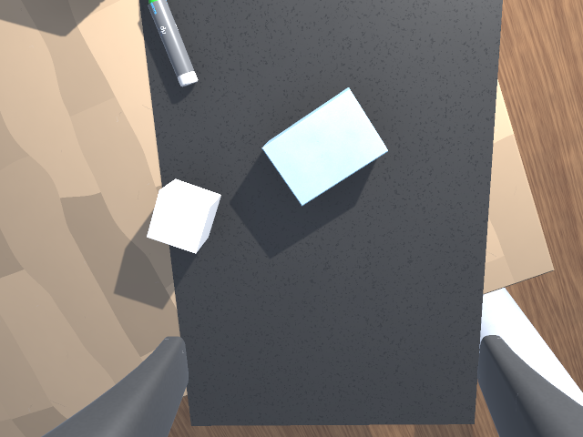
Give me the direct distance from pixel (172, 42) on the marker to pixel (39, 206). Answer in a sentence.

Measured point to point, pixel (172, 42) on the marker and pixel (39, 206) are 8 inches apart.

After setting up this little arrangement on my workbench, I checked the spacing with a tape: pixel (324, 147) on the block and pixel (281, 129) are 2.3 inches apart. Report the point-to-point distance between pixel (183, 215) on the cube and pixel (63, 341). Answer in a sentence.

The distance from pixel (183, 215) on the cube to pixel (63, 341) is 8.5 inches.

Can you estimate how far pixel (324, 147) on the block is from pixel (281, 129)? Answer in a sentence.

The straight-line distance between pixel (324, 147) on the block and pixel (281, 129) is 2.3 inches.

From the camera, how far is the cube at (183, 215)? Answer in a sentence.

Along the camera's viewing axis, the cube at (183, 215) is 17.4 inches out.

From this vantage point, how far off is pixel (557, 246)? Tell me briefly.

The distance between the lens and pixel (557, 246) is 44.3 inches.

